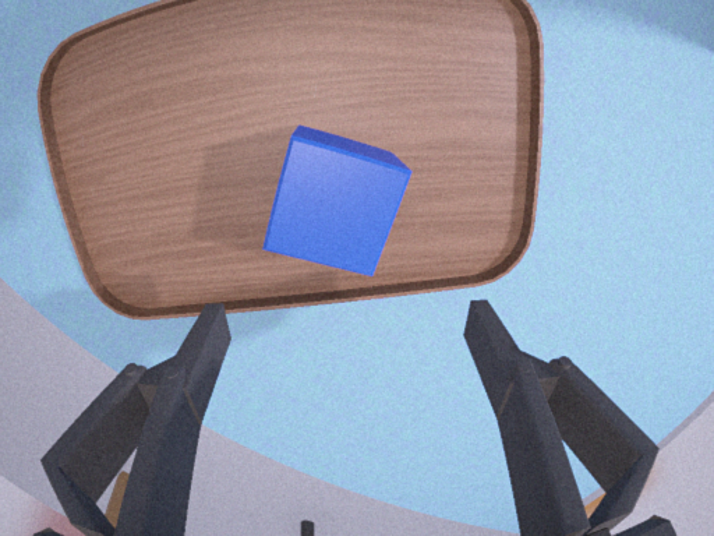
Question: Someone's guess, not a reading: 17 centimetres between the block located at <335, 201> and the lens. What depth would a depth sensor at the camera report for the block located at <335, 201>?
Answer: Its depth is about 12.6 centimetres.

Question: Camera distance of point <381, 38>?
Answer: Approximately 13.7 centimetres.

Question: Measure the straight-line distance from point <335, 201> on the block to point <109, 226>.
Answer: Looks like 13 centimetres.

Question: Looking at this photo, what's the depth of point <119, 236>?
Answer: It's 16.6 centimetres away.

